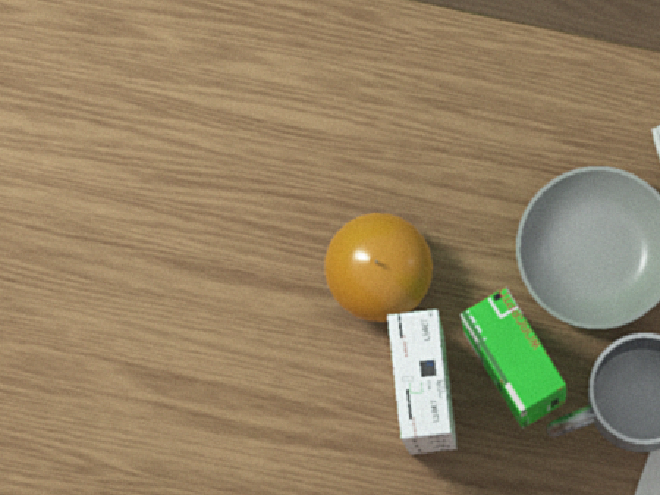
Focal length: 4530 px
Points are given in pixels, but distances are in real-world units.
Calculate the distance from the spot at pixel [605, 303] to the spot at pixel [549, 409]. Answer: 0.3 feet
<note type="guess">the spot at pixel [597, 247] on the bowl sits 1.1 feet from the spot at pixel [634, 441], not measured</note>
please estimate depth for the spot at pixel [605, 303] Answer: 11.1 feet
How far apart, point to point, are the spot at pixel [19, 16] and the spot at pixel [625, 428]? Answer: 1.8 feet
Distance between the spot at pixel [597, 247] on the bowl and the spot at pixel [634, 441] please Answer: 0.6 feet
